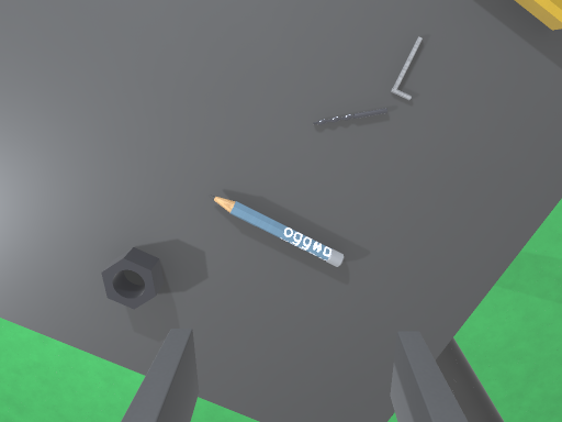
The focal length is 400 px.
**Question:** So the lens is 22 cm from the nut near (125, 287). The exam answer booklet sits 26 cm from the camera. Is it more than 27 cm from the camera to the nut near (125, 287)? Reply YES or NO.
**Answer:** NO

